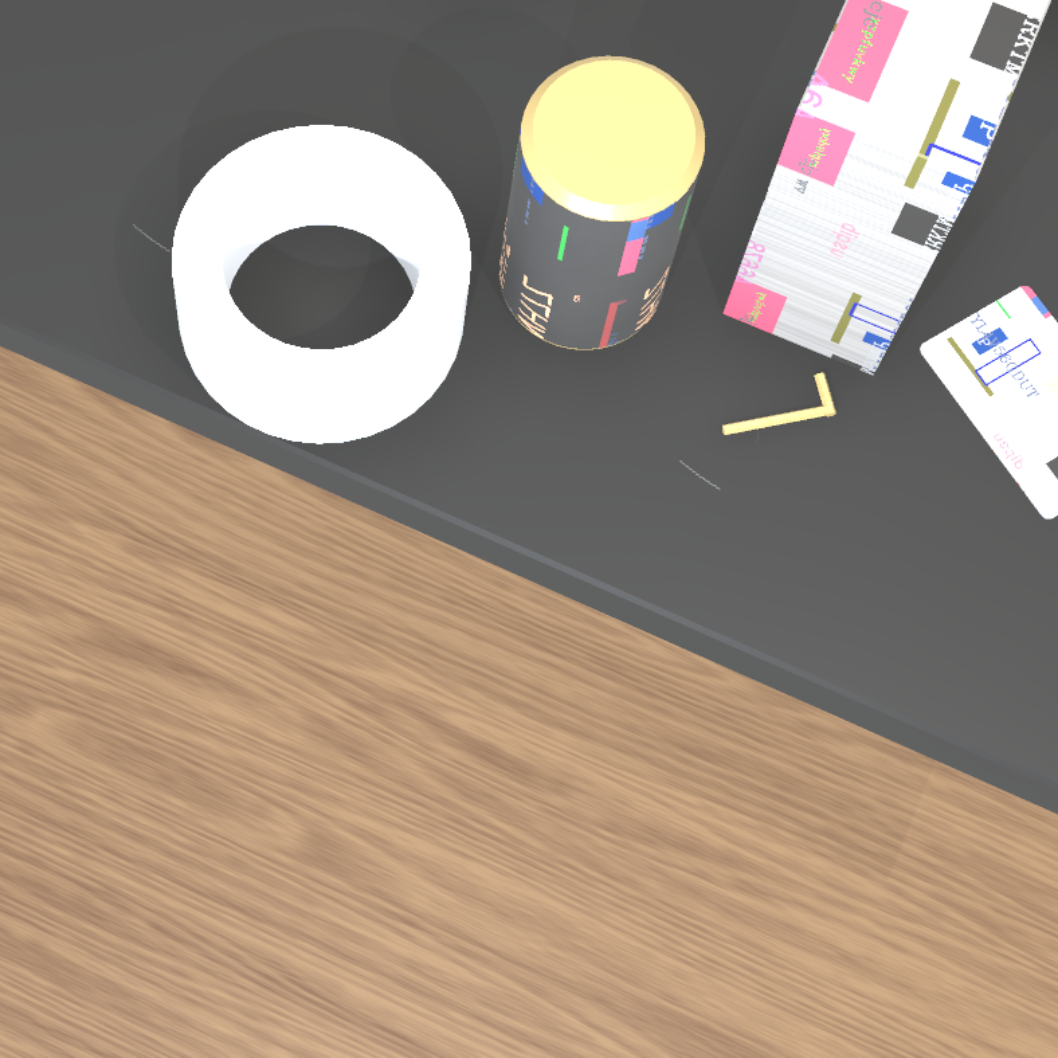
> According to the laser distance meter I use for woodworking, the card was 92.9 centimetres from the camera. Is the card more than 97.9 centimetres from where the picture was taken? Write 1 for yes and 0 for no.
0
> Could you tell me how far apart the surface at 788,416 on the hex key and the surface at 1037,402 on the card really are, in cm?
roughly 9.3 centimetres
